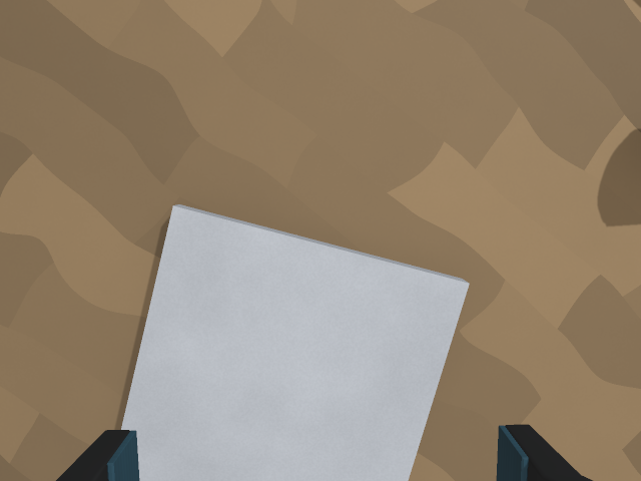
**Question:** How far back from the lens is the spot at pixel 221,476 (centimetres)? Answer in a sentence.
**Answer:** Along the camera's viewing axis, the spot at pixel 221,476 is 17.3 centimetres out.

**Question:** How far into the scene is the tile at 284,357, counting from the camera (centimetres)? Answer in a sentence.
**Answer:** In camera coordinates, the tile at 284,357 has a depth of 16.8 centimetres.

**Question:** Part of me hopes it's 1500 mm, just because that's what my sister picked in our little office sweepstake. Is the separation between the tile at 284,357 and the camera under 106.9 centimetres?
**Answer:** Yep

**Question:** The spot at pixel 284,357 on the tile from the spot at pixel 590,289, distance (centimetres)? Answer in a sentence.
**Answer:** The Euclidean distance from the spot at pixel 284,357 on the tile to the spot at pixel 590,289 measures 11.1 centimetres.

